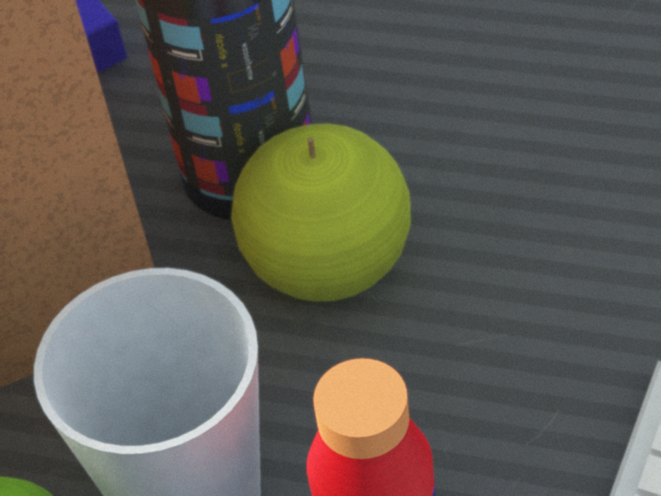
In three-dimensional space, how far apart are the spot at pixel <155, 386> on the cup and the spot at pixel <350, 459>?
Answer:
0.14 metres
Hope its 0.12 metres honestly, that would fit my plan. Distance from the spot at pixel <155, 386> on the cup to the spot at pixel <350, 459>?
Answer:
0.14 metres
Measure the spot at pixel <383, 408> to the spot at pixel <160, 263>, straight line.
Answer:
0.243 metres
